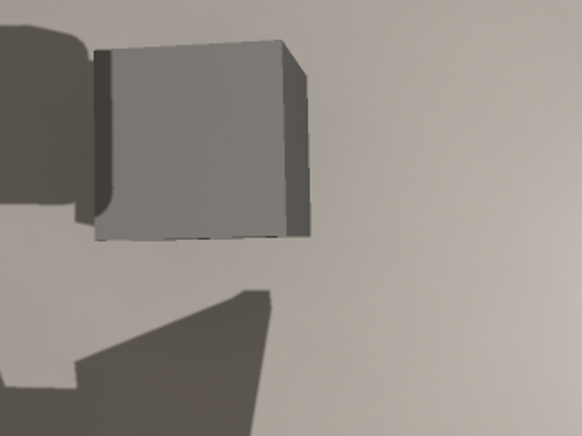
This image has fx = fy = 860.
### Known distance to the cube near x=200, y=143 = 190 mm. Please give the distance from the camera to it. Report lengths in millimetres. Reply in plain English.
Measured from the camera, the cube near x=200, y=143 is 190 mm away.

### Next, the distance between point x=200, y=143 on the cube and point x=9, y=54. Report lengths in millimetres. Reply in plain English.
In the real scene, point x=200, y=143 on the cube and point x=9, y=54 are separated by 85 mm, point to point.

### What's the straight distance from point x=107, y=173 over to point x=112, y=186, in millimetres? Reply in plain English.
From point x=107, y=173 to point x=112, y=186 it is 3 mm.

